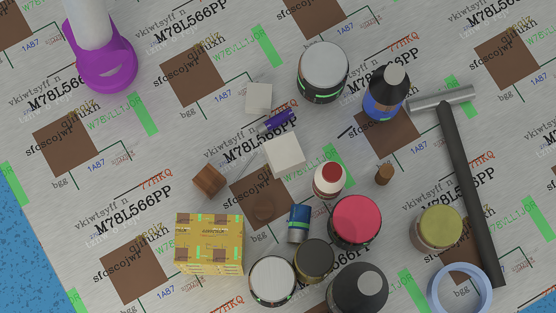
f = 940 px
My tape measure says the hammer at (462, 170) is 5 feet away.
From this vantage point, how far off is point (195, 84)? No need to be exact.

That's 5 feet.

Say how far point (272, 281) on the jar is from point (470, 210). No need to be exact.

Straight line: 1 foot.

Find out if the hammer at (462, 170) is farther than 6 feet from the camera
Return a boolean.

False

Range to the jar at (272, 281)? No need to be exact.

5 feet from the camera.

